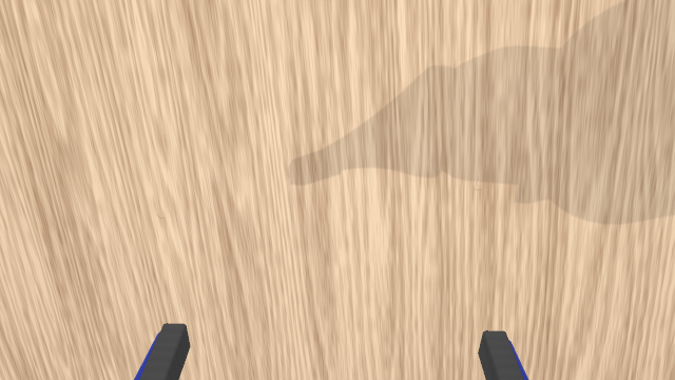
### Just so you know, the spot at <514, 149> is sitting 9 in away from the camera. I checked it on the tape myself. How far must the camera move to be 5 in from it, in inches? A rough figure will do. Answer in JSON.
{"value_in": 4}

